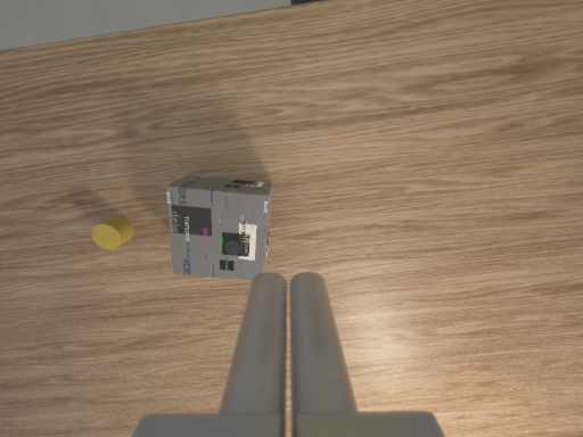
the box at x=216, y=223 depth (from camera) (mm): 289
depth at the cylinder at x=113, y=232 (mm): 329
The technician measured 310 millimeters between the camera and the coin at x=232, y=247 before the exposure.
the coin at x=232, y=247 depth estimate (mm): 310
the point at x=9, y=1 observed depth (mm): 1067
